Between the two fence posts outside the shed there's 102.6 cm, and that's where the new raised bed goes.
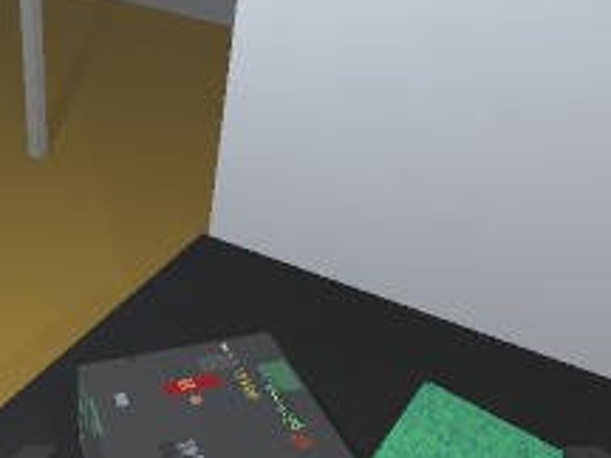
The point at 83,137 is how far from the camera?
246.1 cm
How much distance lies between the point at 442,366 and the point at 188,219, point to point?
152.1 cm
